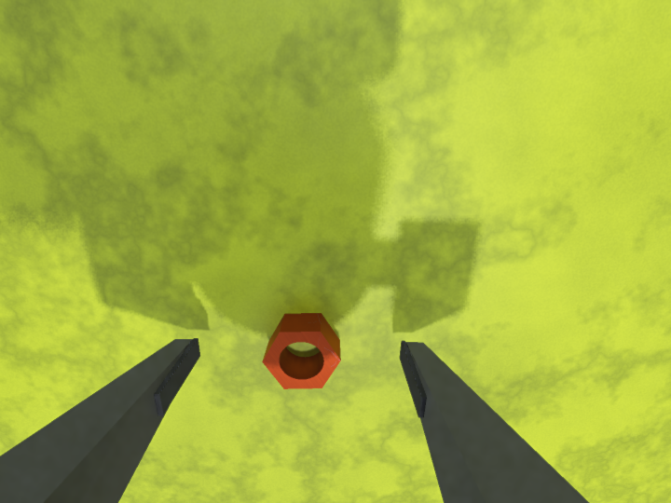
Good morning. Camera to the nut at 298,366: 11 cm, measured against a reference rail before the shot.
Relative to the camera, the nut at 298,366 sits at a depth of 11 cm.
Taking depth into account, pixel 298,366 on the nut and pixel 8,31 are 12.5 cm apart.
